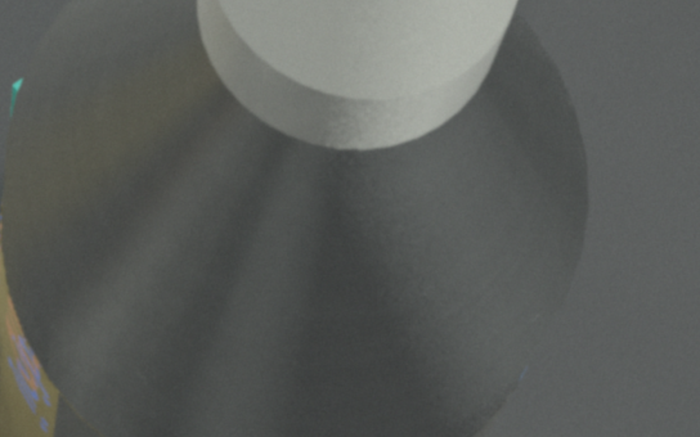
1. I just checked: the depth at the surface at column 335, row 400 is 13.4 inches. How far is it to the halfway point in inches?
6.7 inches
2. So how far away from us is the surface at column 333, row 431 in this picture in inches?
13.5 inches
